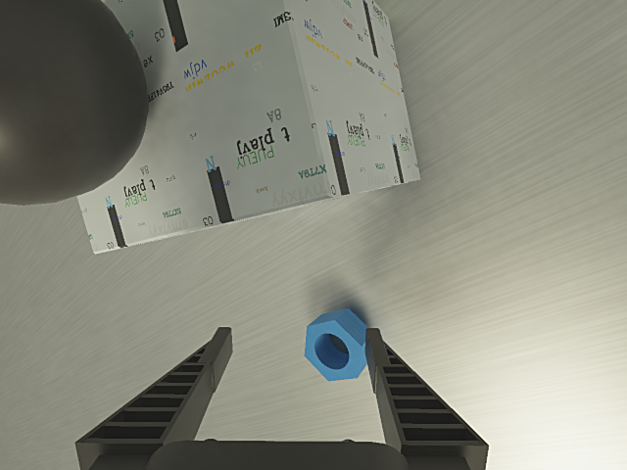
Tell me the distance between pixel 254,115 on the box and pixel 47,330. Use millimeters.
444 mm.
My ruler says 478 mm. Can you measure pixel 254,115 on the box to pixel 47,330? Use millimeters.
478 mm.
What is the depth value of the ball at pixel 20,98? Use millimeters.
66 mm.
